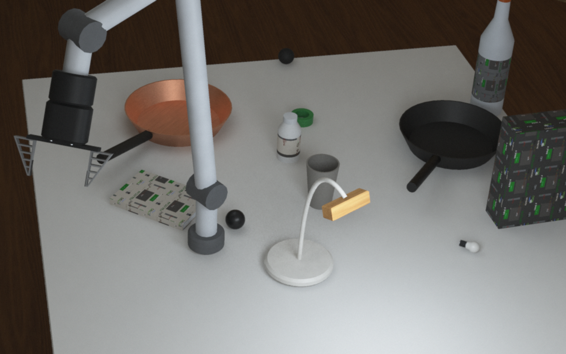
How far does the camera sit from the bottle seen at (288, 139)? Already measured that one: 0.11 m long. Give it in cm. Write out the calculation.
Physical size = 11.0 cm (your figure)
Edges: (287, 163), (290, 112)
Apparent size = sqrt((290 - 287)**2 + (163 - 112)**2) = 51 px
Focal length ~ 1160 px
Depth = focal length * physical size / apparent size = 1160 * 11.0 / 51 = 250.2 cm
